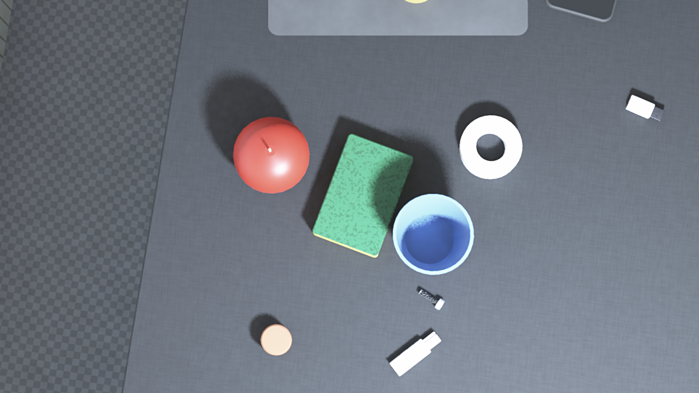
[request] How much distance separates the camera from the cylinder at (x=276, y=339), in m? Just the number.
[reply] 1.79
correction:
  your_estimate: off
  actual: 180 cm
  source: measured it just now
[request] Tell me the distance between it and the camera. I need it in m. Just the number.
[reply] 1.8
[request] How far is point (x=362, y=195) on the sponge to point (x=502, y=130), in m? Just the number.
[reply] 0.16
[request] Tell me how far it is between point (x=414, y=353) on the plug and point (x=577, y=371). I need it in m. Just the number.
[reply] 0.17
